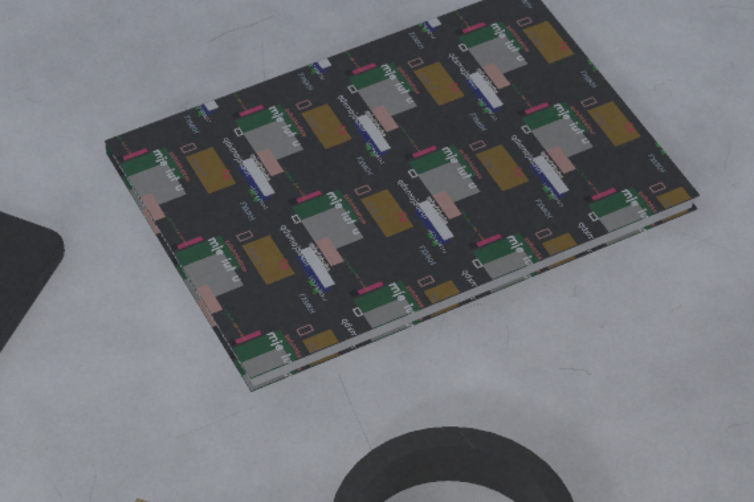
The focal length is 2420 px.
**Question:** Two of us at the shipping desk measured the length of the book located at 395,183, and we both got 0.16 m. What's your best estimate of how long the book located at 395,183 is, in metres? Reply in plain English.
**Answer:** The answer is 0.16 m.

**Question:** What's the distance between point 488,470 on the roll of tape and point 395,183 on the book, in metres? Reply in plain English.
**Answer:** 0.114 m

